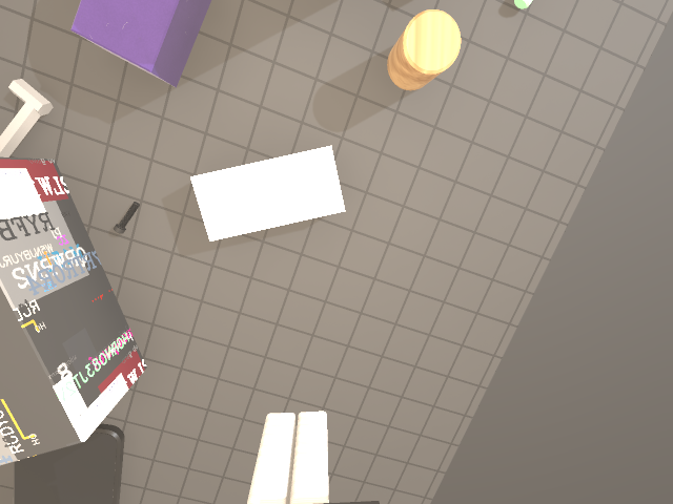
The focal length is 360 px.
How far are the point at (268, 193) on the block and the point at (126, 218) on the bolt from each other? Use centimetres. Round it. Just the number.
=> 9
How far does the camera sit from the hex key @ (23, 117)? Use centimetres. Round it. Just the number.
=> 20
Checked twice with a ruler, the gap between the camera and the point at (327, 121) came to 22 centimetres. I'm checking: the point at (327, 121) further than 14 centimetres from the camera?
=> Yes.
